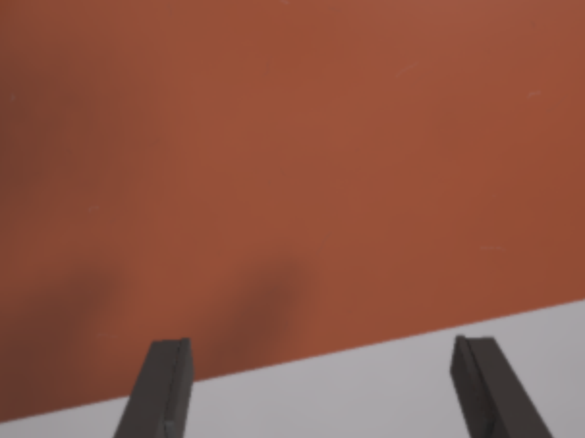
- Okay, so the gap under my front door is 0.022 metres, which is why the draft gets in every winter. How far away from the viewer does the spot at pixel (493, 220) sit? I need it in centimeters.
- Roughly 28 cm.
